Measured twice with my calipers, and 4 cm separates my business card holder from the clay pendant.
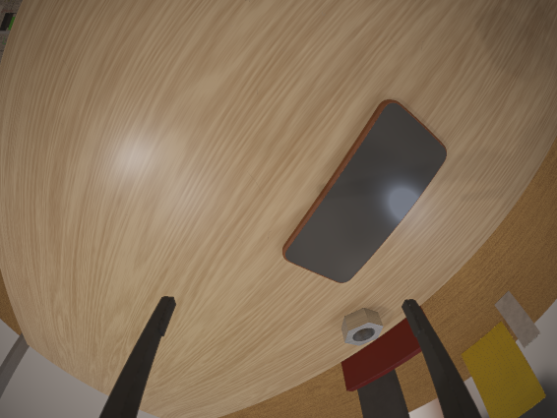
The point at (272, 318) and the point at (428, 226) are 17.4 cm apart.
